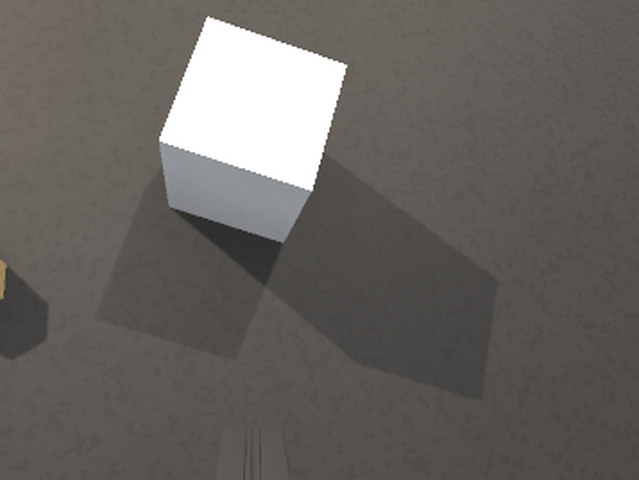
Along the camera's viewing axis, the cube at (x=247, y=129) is 6.4 inches out.
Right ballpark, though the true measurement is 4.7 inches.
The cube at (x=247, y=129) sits 4.7 inches from the camera.
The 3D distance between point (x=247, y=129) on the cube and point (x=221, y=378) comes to 2.9 inches.
